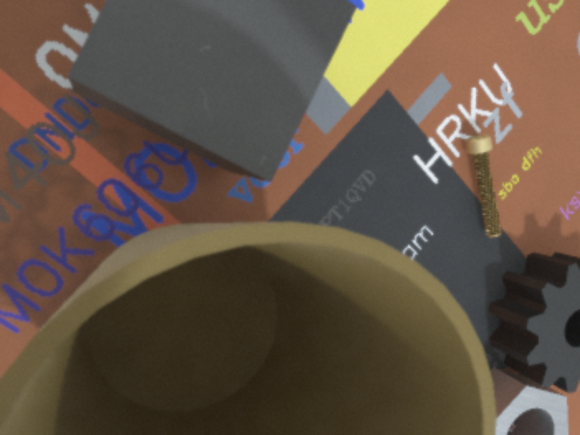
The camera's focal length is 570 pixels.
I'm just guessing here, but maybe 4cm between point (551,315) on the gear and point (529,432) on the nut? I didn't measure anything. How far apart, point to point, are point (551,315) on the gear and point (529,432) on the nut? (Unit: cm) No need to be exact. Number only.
6
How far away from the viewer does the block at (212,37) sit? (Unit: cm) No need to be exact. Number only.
13
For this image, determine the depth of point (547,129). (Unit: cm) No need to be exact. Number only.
22
